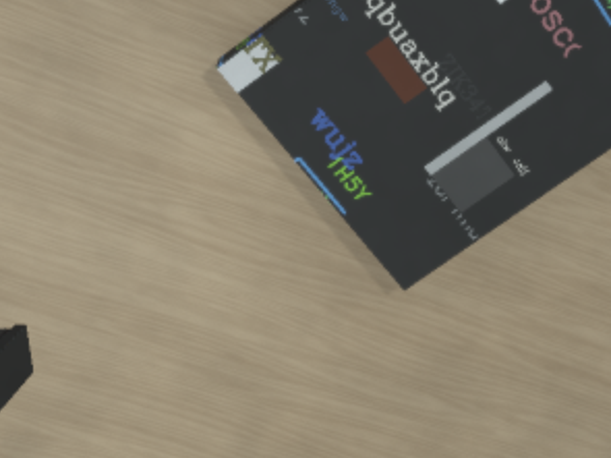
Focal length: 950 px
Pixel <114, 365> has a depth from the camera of 53.7cm.
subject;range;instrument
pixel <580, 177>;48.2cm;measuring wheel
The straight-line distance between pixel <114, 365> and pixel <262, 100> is 17.4cm.
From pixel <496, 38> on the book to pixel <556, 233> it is 11.9cm.
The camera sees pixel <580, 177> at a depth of 48.2cm.
